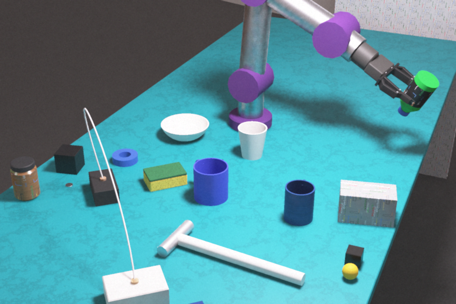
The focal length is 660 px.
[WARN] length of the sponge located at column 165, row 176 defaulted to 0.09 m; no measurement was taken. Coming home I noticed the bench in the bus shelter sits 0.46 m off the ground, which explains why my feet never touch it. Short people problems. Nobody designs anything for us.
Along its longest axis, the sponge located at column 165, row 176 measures 0.11 m.
